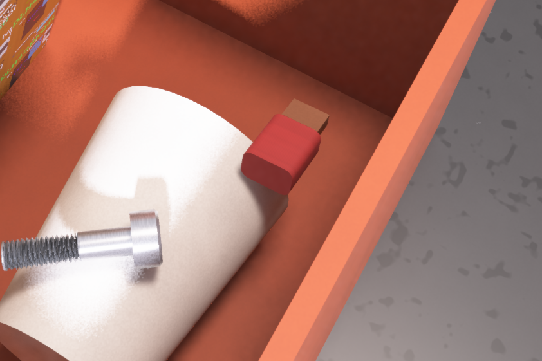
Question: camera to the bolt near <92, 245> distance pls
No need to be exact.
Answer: The camera sees the bolt near <92, 245> at a depth of 33 cm.

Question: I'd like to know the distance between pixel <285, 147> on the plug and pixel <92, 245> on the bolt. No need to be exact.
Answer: In the real scene, pixel <285, 147> on the plug and pixel <92, 245> on the bolt are separated by 8 cm, point to point.

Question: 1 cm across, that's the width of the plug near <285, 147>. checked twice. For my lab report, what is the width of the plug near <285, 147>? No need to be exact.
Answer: The true width of the plug near <285, 147> is 1 cm.

